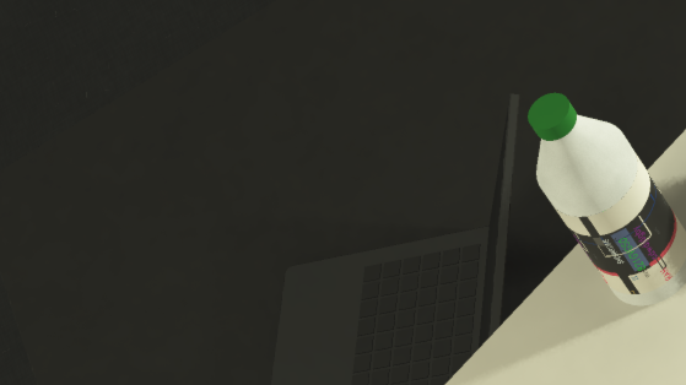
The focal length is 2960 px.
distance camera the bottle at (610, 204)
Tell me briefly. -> About 200 cm.
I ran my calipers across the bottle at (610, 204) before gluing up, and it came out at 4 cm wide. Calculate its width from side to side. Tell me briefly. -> The stated value is 4 cm.
